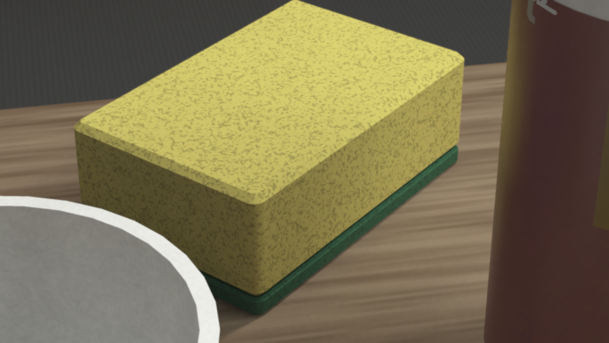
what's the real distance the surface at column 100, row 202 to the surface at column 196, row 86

1.8 inches

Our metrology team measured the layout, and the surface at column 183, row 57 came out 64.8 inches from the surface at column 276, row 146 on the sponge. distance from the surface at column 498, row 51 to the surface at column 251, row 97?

65.3 inches

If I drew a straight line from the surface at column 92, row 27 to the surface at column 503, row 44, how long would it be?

23.8 inches

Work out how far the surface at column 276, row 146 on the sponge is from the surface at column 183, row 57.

64.8 inches

